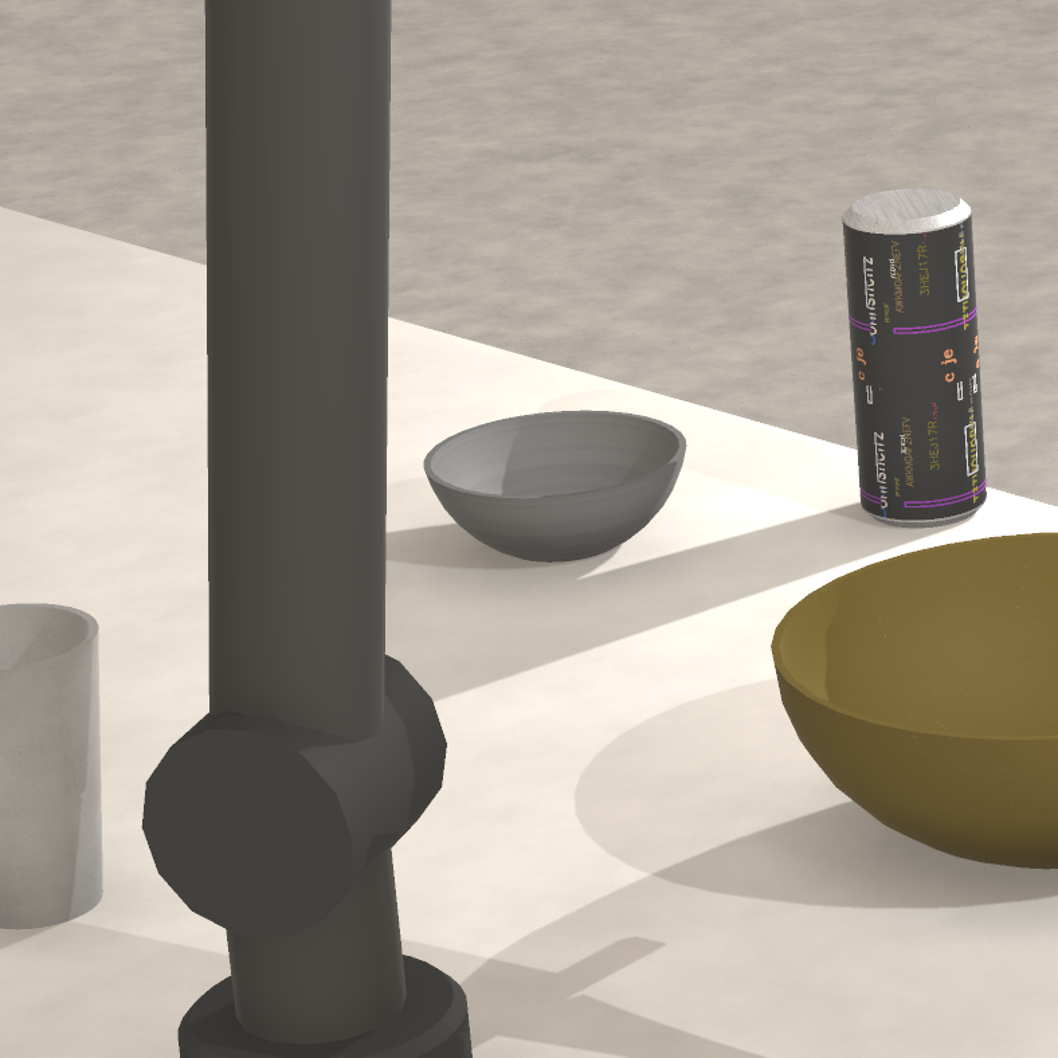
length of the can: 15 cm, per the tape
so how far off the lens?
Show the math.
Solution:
True size = 15.0 cm (as stated)
Endpoints: (905, 190), (924, 526)
Size in pixels = √((924 − 905)² + (526 − 190)²) = 337 px
Focal length ≈ 4620 px
Depth = focal length × true size ÷ size in pixels = 4620 × 15.0 ÷ 337 = 205.6 cm
